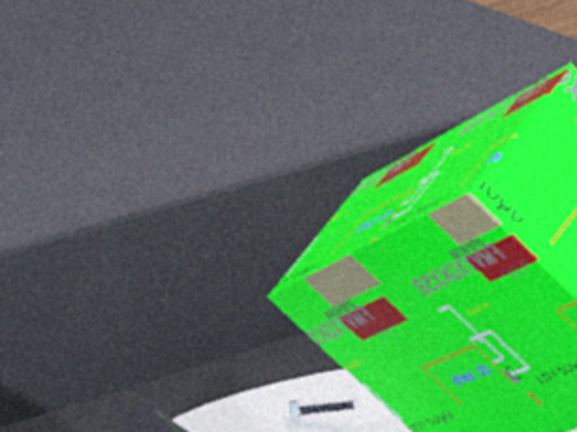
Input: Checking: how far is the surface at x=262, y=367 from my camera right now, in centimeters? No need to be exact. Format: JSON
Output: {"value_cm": 141}
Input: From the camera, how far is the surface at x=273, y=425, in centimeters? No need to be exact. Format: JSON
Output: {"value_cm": 132}
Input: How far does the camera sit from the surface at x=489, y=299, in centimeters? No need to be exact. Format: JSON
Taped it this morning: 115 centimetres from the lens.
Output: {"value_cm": 115}
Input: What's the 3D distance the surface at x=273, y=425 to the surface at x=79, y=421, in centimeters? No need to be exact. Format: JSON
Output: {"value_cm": 10}
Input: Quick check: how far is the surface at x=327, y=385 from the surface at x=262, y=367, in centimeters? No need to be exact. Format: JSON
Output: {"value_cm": 6}
